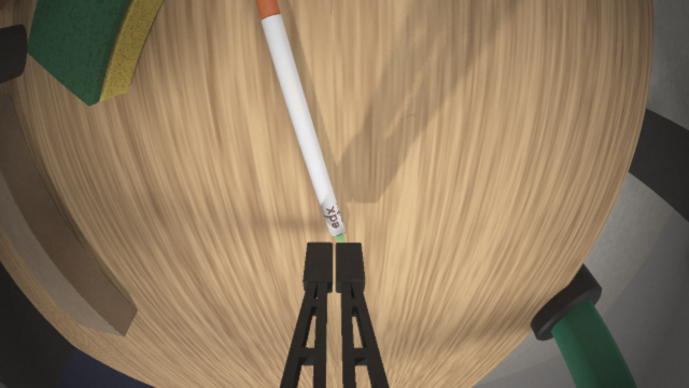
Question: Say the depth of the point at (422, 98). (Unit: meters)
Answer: 0.09

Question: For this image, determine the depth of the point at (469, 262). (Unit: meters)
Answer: 0.137

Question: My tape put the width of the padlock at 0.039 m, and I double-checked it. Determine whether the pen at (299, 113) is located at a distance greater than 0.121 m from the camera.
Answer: No.

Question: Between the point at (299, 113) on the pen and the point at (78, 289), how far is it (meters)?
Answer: 0.228

